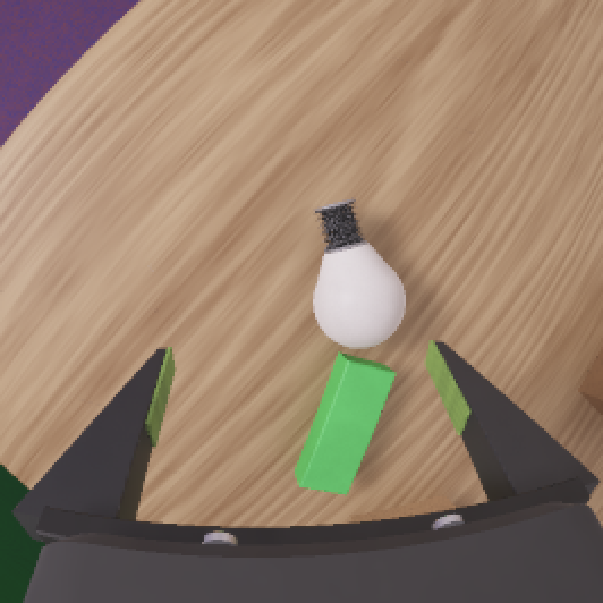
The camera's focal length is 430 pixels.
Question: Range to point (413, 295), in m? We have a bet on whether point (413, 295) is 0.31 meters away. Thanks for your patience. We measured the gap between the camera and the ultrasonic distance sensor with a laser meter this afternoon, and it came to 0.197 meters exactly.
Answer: 0.282 meters

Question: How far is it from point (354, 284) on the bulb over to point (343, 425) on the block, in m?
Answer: 0.092 meters

